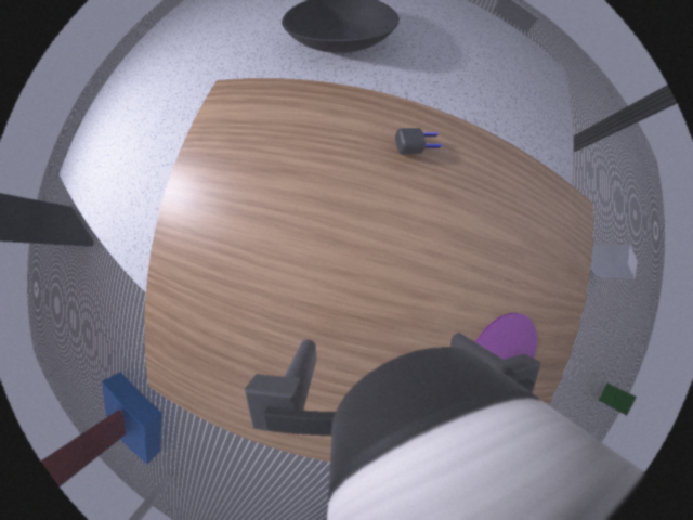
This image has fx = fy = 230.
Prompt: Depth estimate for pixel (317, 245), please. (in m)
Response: 0.19

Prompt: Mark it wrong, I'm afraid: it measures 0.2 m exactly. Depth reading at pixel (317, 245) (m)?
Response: 0.2

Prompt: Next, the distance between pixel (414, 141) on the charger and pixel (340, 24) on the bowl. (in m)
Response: 0.24

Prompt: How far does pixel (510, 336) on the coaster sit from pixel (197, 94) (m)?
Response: 0.49

